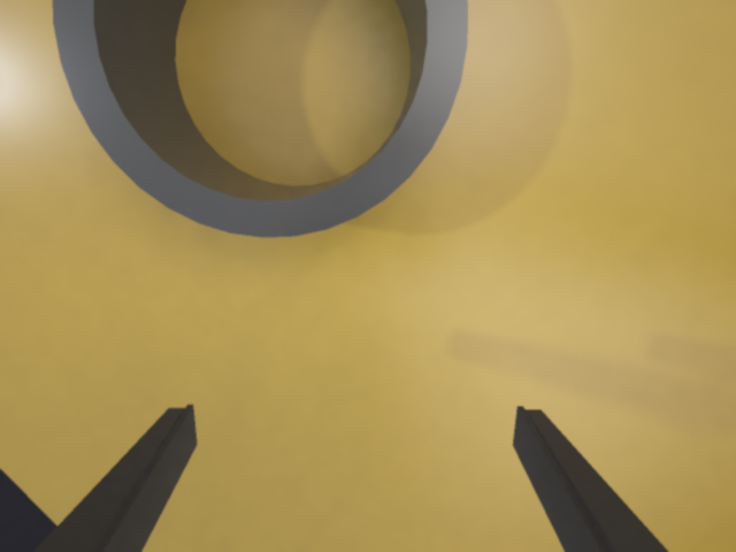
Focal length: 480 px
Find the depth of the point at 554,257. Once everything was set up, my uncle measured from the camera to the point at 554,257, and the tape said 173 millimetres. 173 millimetres
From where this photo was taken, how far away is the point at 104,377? 186 millimetres
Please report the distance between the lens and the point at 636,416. 189 millimetres
